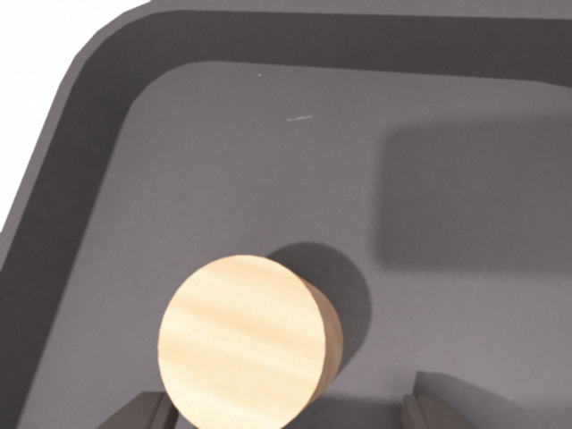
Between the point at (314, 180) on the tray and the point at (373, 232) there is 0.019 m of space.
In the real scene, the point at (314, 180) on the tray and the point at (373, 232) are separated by 0.019 m, point to point.
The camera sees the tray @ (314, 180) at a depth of 0.1 m.
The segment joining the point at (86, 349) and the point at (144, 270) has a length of 0.024 m.
